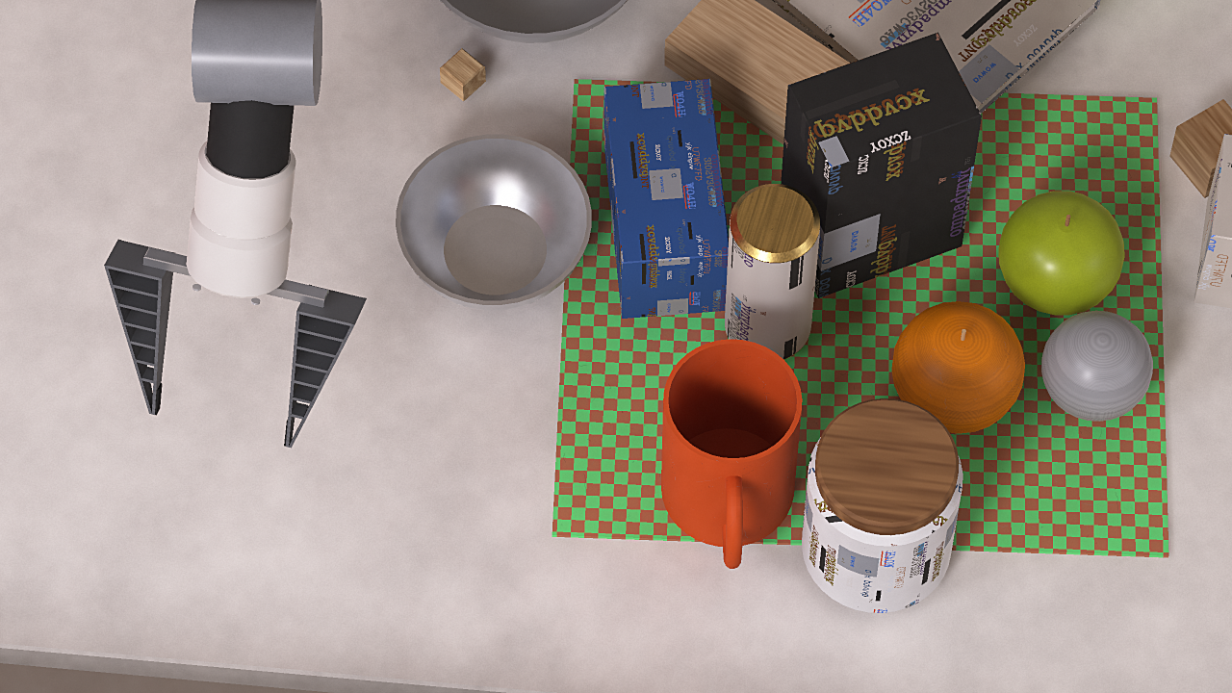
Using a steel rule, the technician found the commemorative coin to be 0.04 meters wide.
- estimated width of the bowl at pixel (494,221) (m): 0.11
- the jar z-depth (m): 2.41
